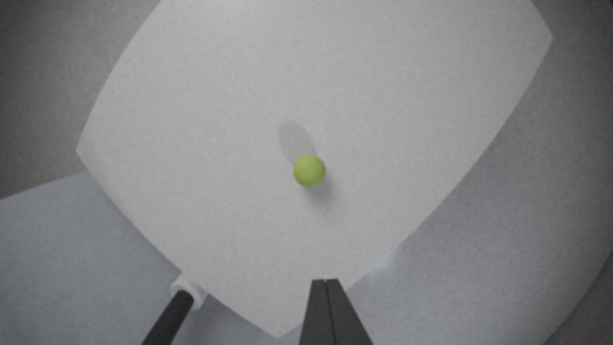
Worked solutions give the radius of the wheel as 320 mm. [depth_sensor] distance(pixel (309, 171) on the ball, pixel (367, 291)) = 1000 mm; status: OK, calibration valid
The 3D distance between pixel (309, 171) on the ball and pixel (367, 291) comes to 1000 mm.
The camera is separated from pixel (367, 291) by 1066 mm.
